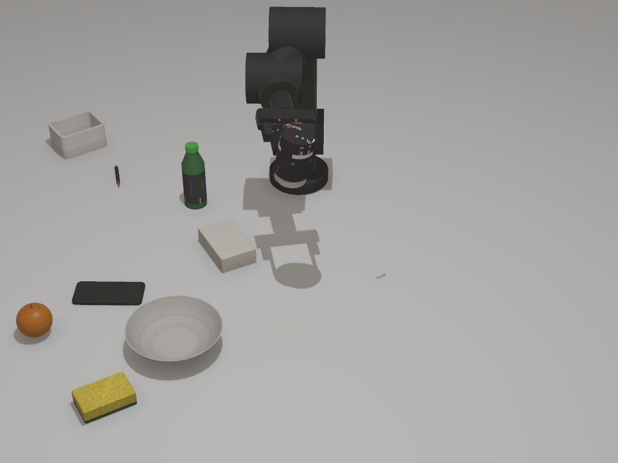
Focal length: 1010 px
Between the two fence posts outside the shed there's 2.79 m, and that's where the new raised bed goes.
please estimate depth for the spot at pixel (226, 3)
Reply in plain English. 3.33 m or so.
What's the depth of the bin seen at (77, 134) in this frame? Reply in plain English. 2.54 m, roughly.
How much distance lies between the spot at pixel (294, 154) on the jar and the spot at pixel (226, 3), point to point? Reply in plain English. Just about 1.53 m.
